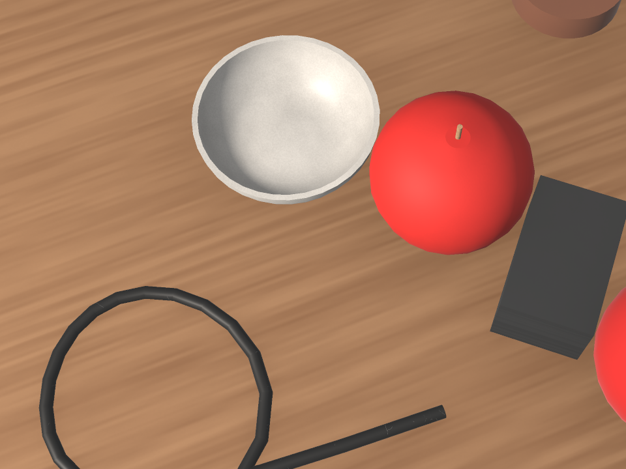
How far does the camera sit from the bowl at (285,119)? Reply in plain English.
The bowl at (285,119) sits about 57.7 cm away.
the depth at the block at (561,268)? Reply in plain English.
49.9 cm, roughly.
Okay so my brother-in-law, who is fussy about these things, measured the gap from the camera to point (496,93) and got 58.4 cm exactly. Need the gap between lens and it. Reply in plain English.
It's 58.4 cm away.
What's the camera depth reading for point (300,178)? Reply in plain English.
Depth: 56.3 cm.
